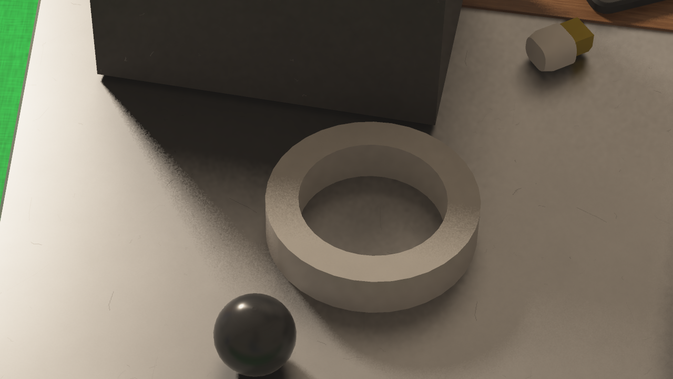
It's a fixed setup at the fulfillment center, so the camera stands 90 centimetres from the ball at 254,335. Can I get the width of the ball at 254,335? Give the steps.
Depth = 90.0 cm (as stated)
Edge pixels: (225, 305), (284, 364)
Span in pixels = sqrt((284 - 225)^2 + (364 - 305)^2) = 83 px
Focal length ≈ 1900 px
Actual span = depth * span in pixels / focal length = 90.0 * 83 / 1900 = 3.9 cm
